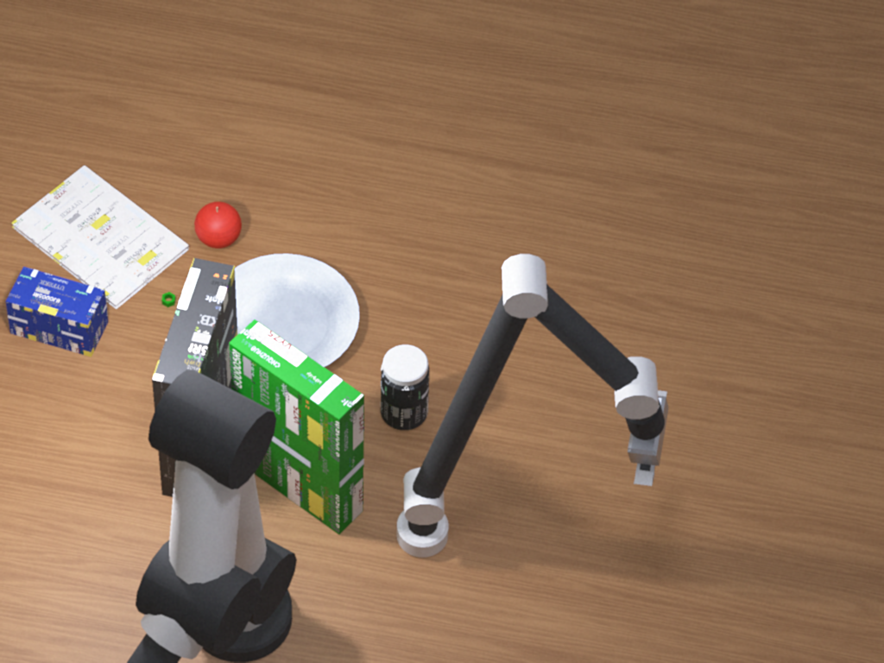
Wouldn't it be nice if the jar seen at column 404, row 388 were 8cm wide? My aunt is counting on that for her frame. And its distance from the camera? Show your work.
Physical span ≈ 6.7 cm
Endpoints: (381, 387), (428, 387)
Apparent span = 428 - 381 = 47 px
Focal length ≈ 3060 px
Depth = focal length × physical span / apparent span = 3060 × 6.7 / 47 = 436.2 cm
